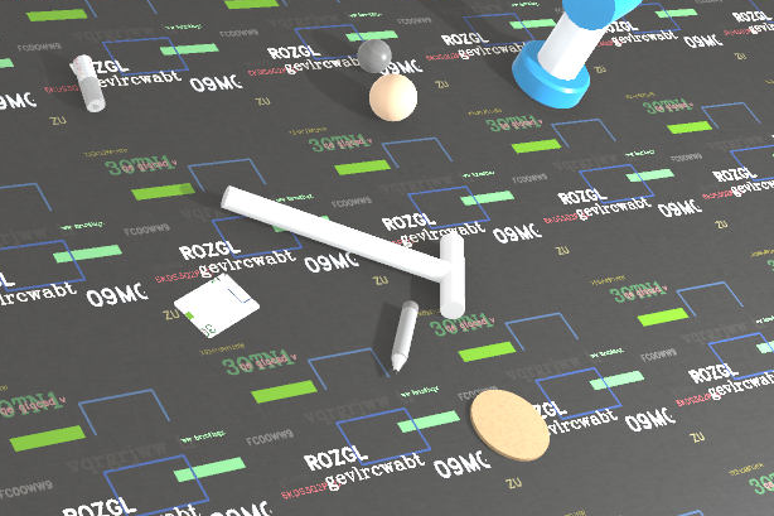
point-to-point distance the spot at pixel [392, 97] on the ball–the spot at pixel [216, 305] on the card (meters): 0.4
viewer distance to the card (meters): 2.2
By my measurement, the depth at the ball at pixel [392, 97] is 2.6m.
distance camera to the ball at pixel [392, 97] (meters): 2.6
